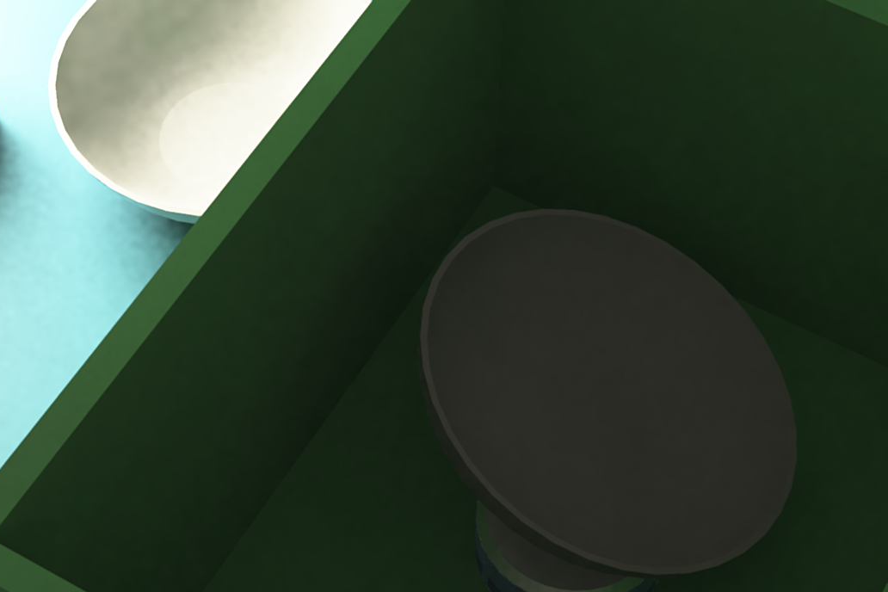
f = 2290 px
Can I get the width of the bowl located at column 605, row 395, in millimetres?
about 177 millimetres
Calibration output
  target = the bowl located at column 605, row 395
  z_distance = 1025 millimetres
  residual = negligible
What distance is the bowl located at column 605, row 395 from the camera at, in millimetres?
1025 millimetres
